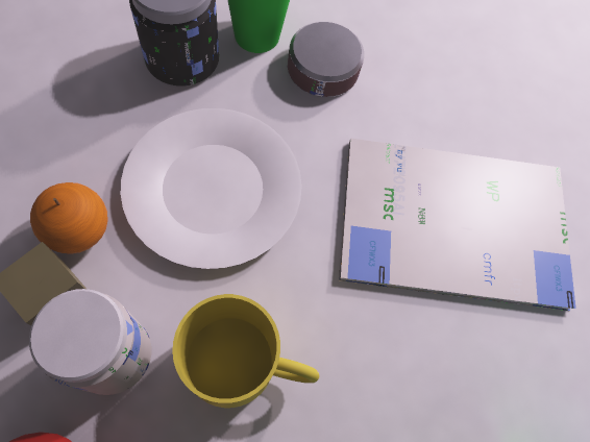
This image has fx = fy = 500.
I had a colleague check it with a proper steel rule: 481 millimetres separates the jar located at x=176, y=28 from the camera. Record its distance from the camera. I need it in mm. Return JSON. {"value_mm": 481}
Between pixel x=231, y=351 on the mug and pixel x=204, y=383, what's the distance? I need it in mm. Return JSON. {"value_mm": 36}
